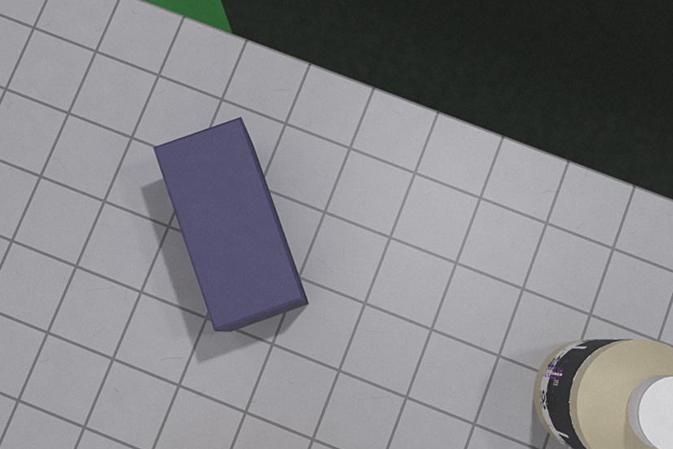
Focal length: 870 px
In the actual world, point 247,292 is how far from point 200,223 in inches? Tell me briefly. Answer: Close to 1.5 inches.
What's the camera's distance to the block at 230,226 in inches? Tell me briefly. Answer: Roughly 16 inches.
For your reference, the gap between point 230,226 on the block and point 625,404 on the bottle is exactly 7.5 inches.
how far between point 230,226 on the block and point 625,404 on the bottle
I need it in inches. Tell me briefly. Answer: It comes to 7.5 inches.
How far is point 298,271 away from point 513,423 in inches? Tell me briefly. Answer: I get 5.5 inches.
